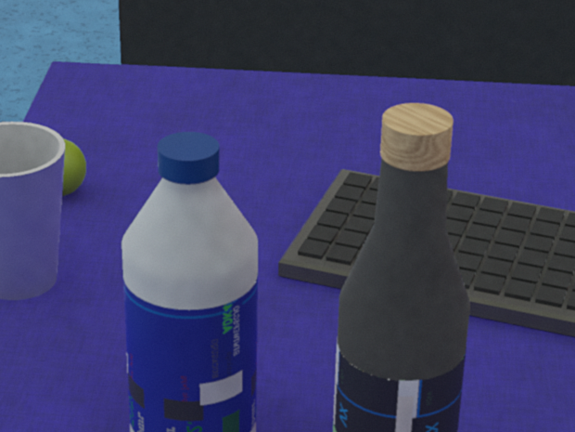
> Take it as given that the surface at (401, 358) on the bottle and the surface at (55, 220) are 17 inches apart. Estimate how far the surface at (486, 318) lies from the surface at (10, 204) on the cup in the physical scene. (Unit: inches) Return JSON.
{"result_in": 16}
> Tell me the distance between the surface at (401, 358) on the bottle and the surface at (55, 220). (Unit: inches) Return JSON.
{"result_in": 17}
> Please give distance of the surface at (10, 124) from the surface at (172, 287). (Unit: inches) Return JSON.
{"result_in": 13}
